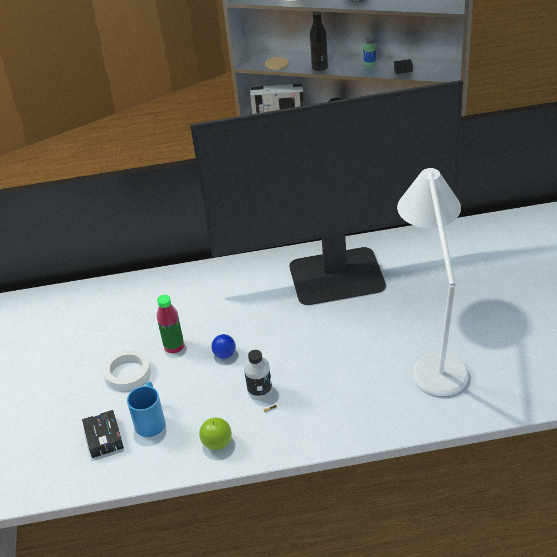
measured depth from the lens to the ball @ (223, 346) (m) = 2.2
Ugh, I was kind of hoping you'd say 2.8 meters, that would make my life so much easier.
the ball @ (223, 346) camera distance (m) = 2.2
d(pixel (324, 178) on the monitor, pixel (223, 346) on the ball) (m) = 0.4
